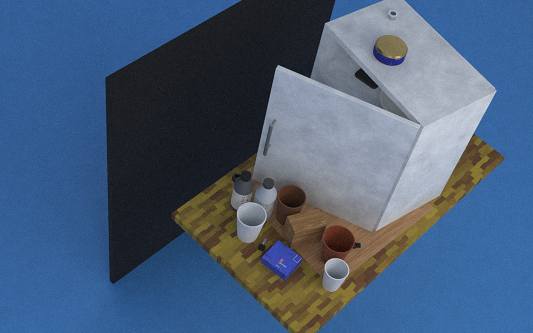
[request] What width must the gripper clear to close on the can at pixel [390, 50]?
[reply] 0.08 meters
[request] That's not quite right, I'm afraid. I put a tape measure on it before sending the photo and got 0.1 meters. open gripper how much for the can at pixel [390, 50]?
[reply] 0.1 meters
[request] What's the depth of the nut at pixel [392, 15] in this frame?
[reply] 2.68 meters
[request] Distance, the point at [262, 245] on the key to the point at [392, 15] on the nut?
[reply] 0.88 meters
